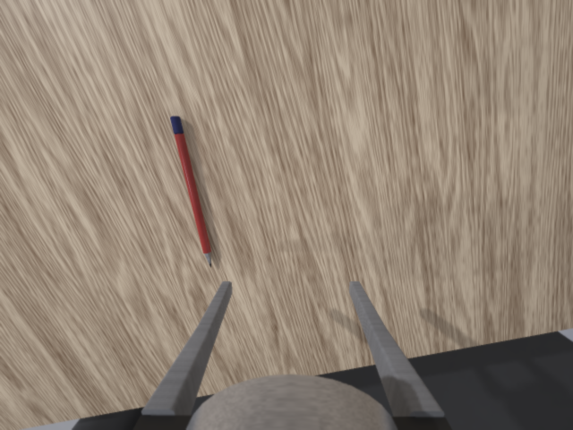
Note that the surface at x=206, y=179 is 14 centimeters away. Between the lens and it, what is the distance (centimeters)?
14 centimeters
